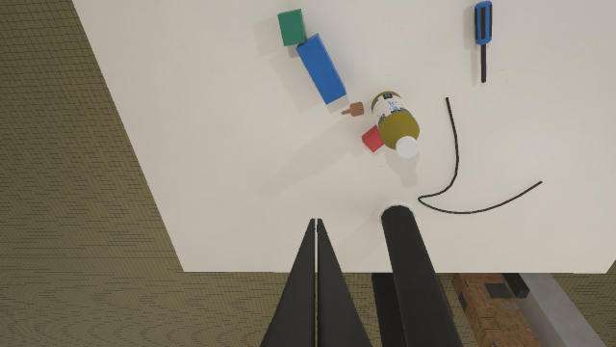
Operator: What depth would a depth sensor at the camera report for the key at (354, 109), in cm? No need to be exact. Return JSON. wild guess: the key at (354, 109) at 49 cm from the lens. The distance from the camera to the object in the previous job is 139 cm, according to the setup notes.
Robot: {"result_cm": 59}
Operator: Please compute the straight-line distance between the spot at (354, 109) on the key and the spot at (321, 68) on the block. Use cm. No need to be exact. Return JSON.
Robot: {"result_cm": 11}
